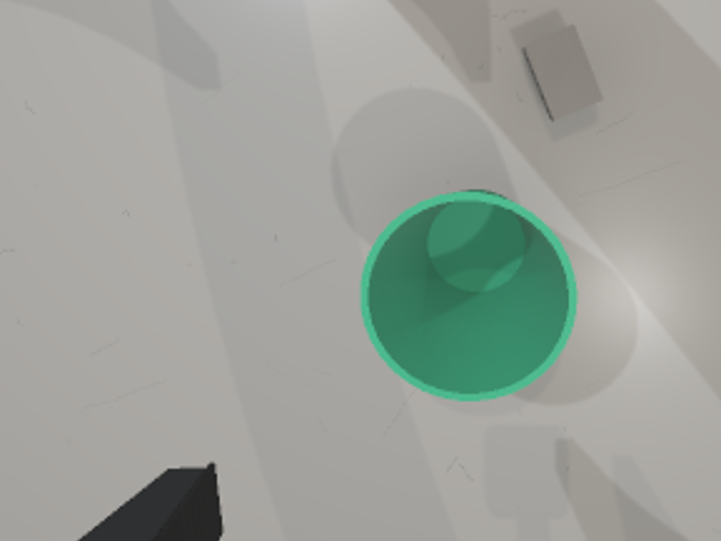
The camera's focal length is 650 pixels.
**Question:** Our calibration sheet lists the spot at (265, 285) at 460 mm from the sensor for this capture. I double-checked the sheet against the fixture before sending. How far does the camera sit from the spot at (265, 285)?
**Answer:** The camera is 460 mm from the spot at (265, 285).

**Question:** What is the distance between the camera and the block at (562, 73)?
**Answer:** 355 mm.

